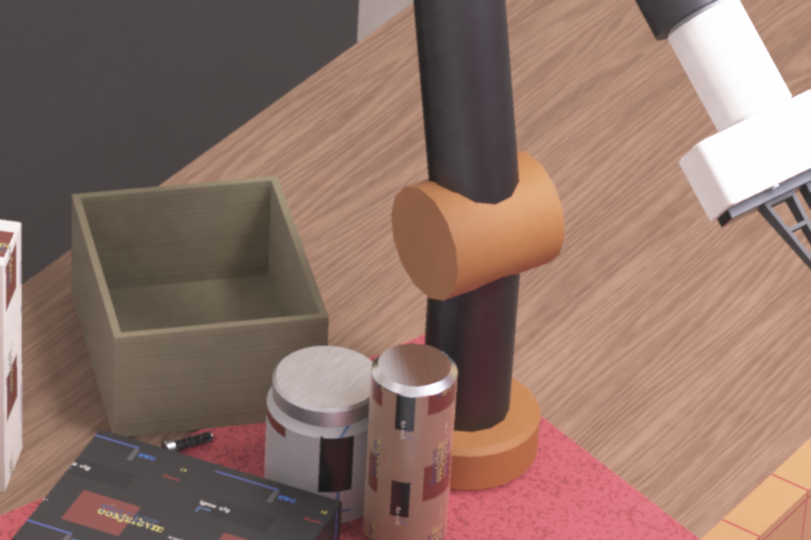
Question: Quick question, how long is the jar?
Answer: It measures roughly 0.09 m.

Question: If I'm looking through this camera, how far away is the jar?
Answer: Looks like 2.76 m.

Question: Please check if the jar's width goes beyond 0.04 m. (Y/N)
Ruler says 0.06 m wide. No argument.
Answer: Y

